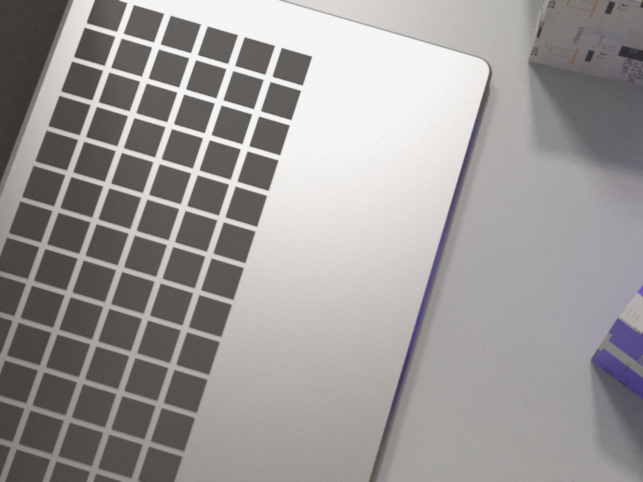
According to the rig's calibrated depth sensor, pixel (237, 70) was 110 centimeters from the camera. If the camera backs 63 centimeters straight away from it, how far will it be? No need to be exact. 173 centimeters
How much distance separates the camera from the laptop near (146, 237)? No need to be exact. 107 centimeters
